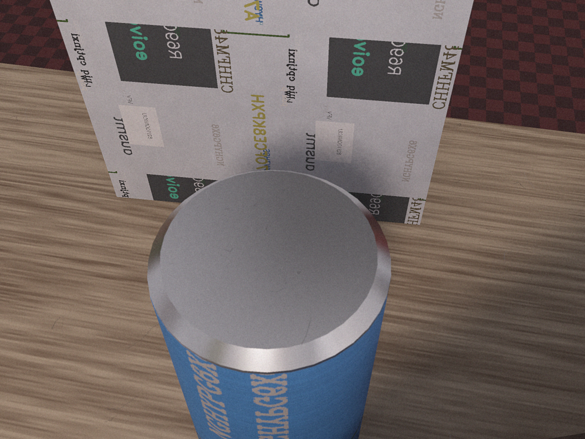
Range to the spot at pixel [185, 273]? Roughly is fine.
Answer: 17 centimetres
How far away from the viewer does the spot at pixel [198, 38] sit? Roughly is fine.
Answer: 26 centimetres
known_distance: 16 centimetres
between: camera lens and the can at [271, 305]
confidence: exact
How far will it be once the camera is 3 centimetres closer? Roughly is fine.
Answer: 13 centimetres
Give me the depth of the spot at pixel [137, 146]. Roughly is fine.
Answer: 31 centimetres
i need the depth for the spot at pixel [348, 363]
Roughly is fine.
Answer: 17 centimetres
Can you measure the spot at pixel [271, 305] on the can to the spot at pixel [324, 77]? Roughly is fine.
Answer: 13 centimetres
